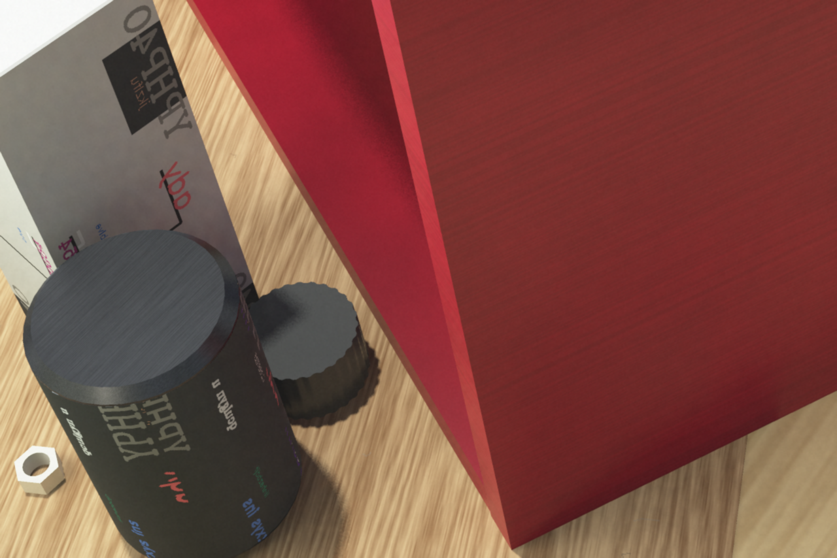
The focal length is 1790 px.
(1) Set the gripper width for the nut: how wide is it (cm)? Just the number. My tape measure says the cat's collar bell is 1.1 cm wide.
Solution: 1.7
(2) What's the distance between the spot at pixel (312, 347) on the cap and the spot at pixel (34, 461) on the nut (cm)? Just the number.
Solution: 11.8
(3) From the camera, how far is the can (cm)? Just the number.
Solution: 57.1
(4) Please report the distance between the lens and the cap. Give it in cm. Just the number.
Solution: 67.6
